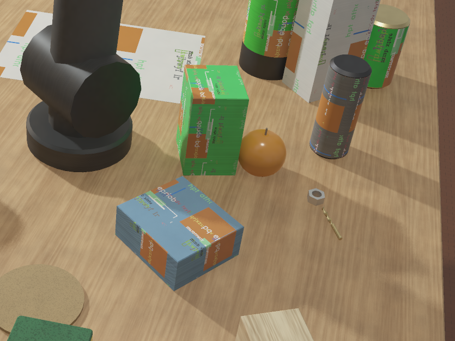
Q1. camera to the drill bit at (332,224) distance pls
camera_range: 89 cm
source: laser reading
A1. 89 cm.

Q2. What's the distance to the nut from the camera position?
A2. 92 cm.

